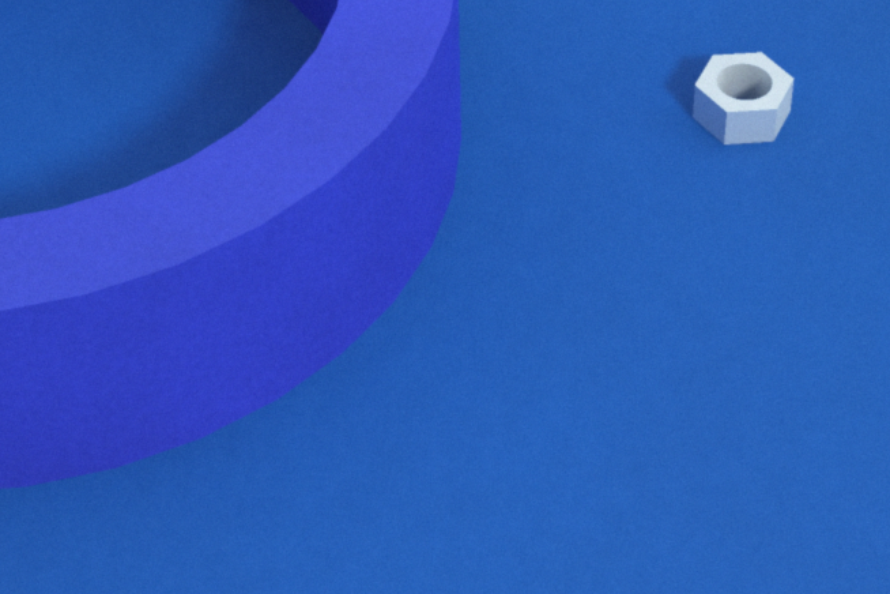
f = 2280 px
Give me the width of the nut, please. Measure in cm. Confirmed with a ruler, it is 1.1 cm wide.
It's 1.1 centimeters, as stated.

